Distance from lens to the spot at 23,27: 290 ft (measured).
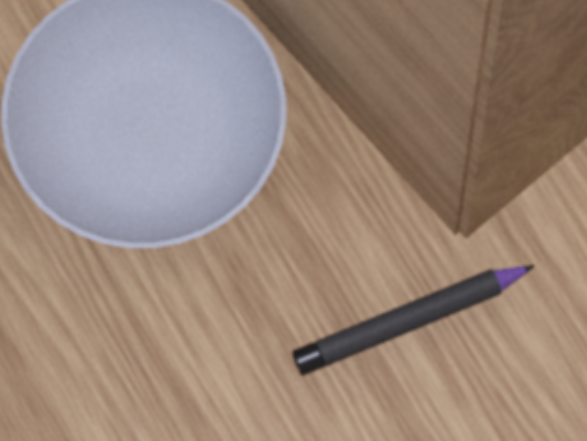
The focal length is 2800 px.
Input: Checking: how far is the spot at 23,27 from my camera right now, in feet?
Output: About 5.4 ft, going by the photo. Is 290 ft a typo?
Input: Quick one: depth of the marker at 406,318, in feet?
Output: Approx. 5.2 ft
